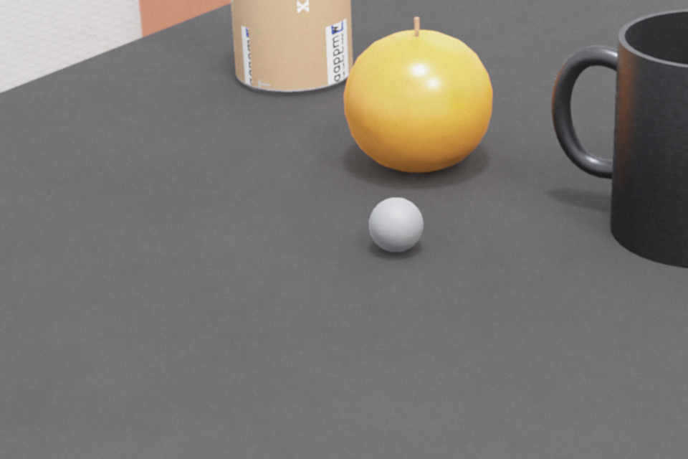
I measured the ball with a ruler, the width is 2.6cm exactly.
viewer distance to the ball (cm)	77.1
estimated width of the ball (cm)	2.6
